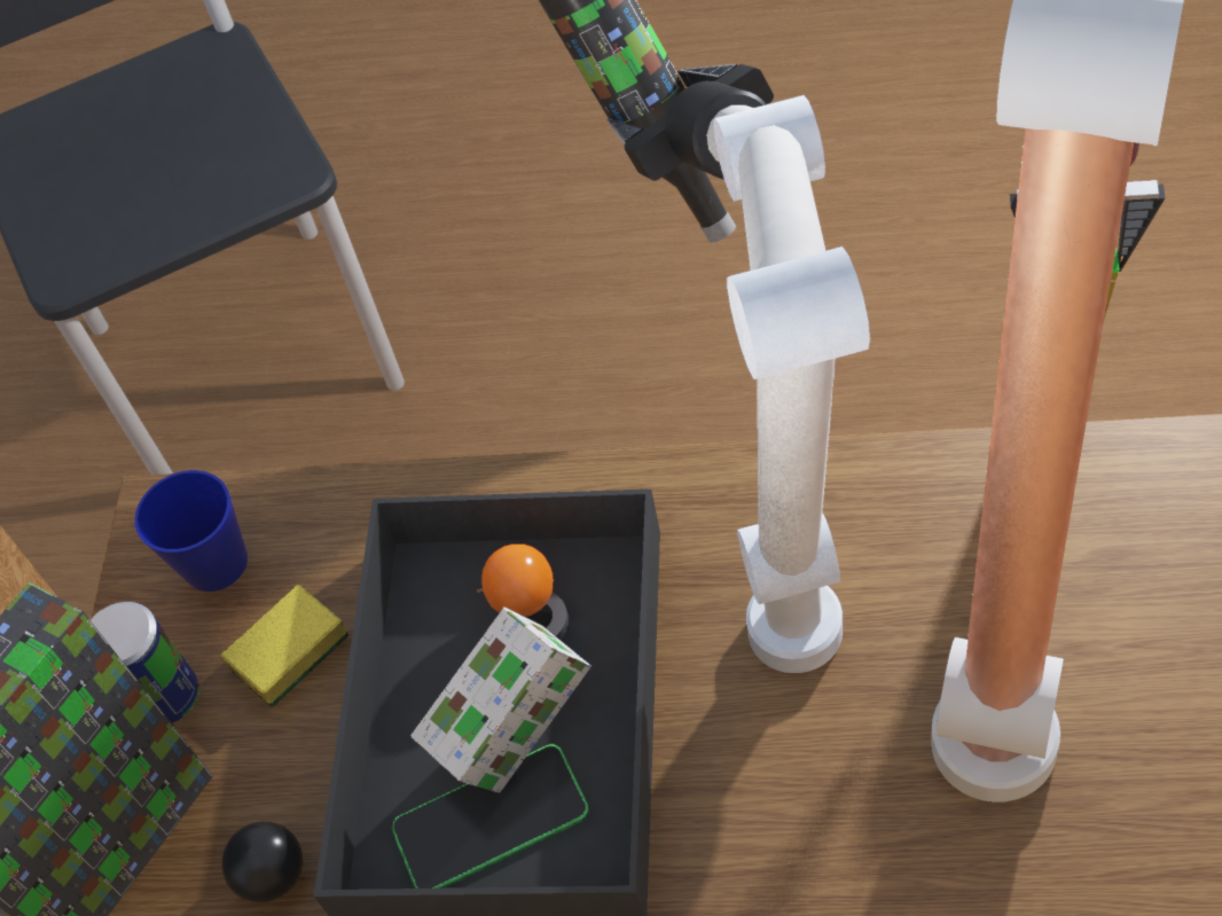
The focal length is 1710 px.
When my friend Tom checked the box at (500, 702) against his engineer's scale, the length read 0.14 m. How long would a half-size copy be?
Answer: 0.07 m.
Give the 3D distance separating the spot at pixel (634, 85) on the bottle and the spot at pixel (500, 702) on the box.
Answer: 0.55 m.
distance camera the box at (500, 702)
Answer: 1.4 m.
